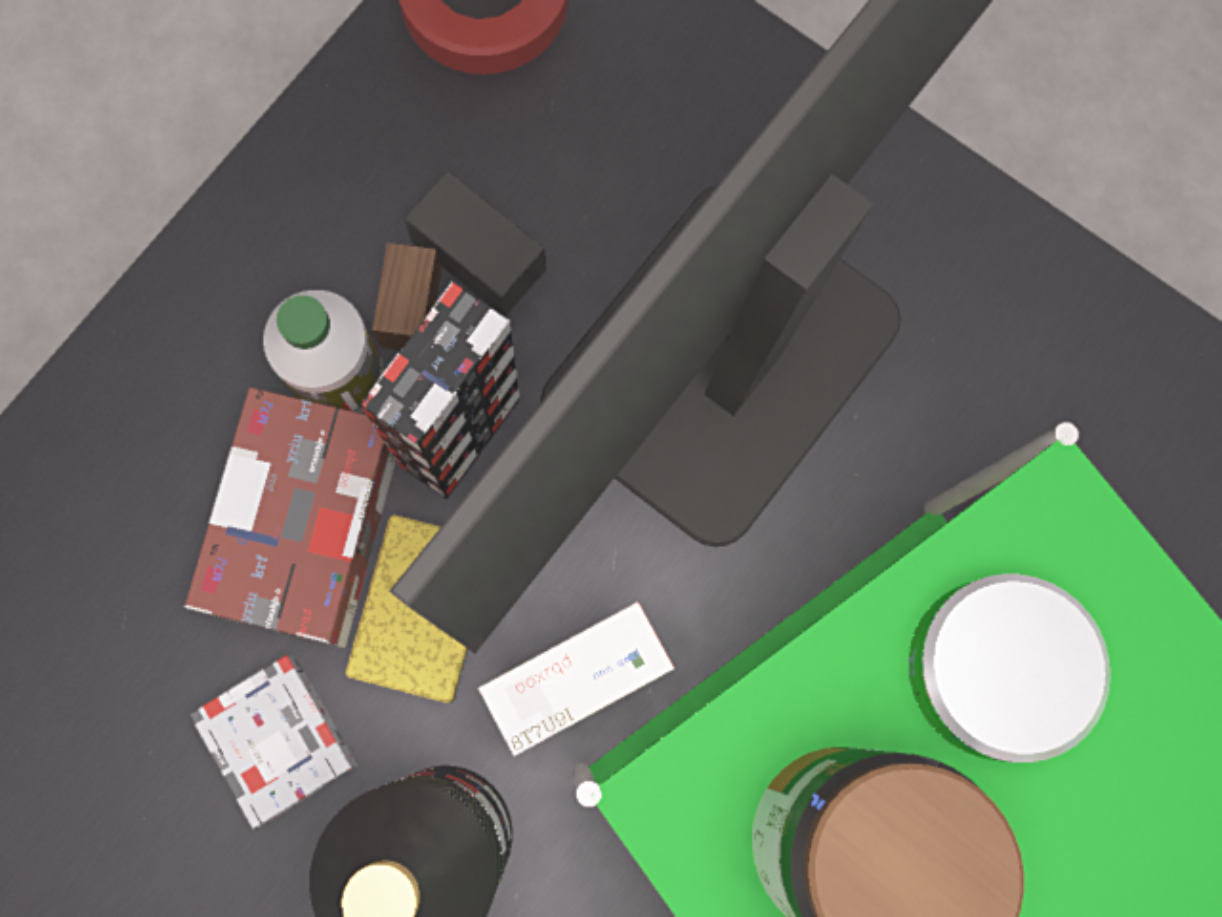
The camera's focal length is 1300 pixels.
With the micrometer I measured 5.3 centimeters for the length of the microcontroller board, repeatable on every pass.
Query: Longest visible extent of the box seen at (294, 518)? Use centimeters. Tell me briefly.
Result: Probably 14.4 centimeters.
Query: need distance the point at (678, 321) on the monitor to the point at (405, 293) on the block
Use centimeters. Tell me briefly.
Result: Approximately 38.9 centimeters.
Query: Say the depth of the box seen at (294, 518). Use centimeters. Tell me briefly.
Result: Looks like 82.3 centimeters.
